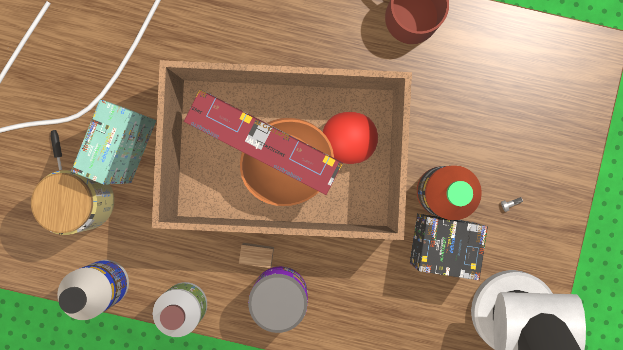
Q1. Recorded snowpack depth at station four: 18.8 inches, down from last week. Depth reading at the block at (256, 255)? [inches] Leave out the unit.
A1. 51.5

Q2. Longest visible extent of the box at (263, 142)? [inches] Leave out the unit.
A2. 7.7

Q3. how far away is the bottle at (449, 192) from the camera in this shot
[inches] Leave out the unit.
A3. 46.2

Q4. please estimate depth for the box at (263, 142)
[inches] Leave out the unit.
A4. 47.4

